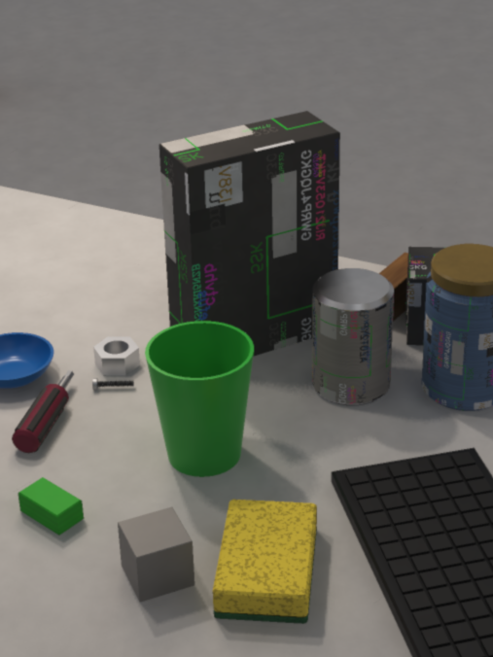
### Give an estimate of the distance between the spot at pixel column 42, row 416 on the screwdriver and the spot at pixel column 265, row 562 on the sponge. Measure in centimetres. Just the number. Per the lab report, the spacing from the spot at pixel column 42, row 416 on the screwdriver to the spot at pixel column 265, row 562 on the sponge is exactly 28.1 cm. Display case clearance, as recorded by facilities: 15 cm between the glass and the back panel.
28.1

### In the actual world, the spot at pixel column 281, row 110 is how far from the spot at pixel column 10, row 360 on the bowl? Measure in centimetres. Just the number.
308.8

